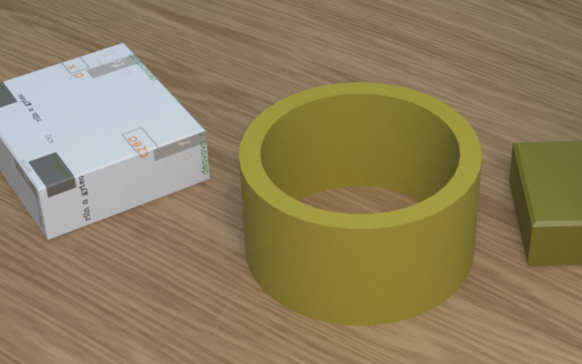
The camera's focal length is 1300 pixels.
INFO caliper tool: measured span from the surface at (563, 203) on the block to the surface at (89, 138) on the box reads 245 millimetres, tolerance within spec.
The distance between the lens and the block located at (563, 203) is 634 millimetres.
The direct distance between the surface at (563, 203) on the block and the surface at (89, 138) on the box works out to 245 millimetres.
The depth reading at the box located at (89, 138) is 678 millimetres.
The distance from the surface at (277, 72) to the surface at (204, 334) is 223 millimetres.
